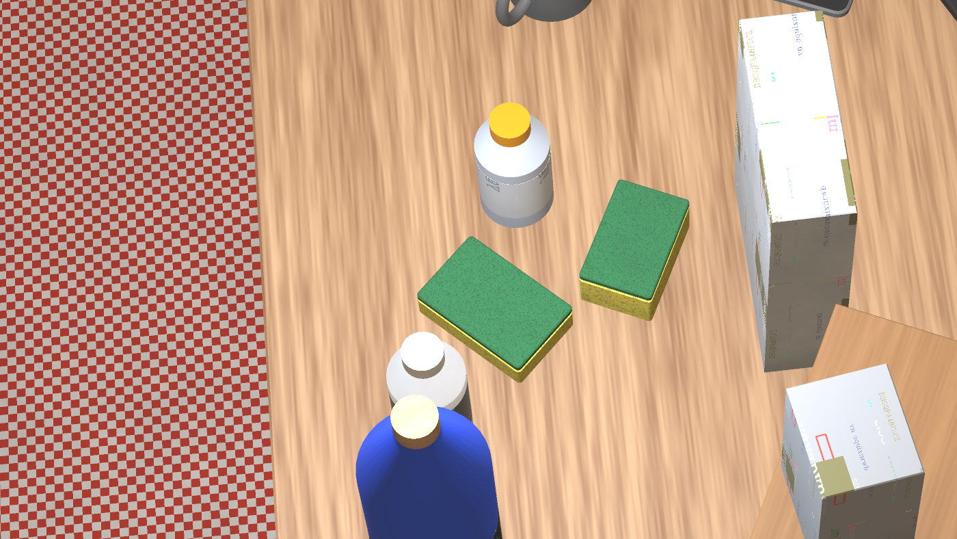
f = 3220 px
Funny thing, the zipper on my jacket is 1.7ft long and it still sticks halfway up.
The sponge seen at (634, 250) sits 7.7ft from the camera.
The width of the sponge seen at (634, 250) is 0.2ft.
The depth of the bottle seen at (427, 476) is 6.6ft.
